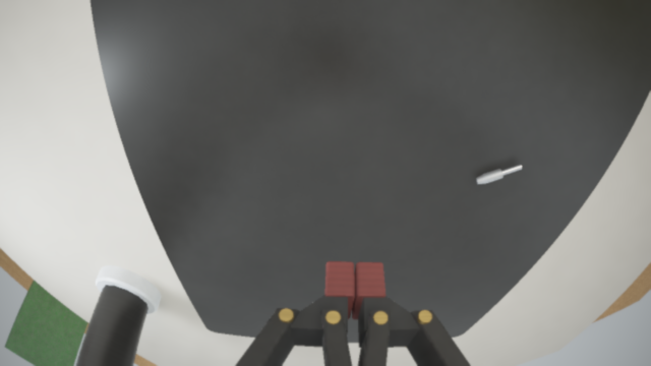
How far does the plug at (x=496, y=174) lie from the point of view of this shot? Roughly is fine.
20 centimeters
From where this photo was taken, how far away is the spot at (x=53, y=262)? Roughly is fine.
32 centimeters
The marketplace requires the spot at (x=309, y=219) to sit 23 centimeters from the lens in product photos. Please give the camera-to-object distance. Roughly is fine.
24 centimeters
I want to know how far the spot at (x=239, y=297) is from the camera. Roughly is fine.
33 centimeters
